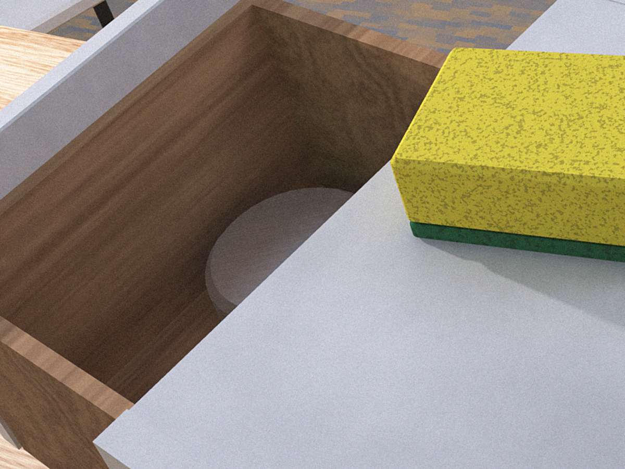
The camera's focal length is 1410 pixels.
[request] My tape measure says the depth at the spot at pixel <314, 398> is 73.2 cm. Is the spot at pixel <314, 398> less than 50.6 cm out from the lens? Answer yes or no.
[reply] No.
